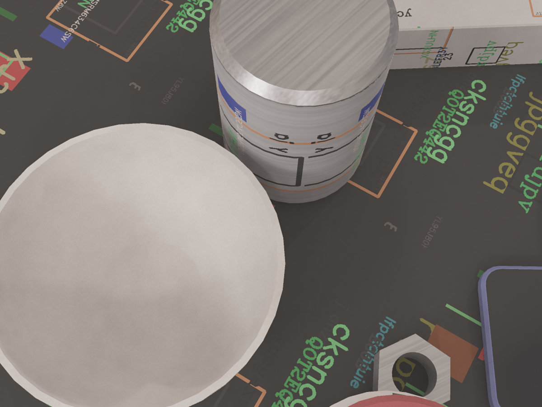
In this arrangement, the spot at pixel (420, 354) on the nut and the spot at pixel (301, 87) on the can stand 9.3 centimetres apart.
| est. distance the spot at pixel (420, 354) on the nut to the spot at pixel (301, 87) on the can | 9.3 centimetres |
